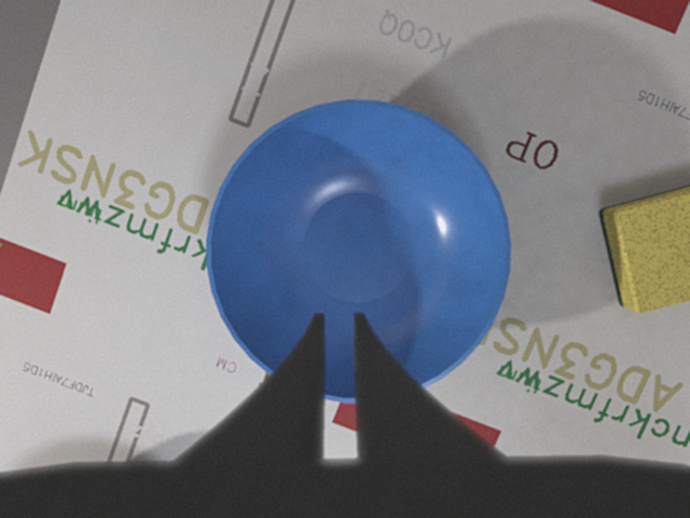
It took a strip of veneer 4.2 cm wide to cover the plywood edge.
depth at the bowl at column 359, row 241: 39 cm.
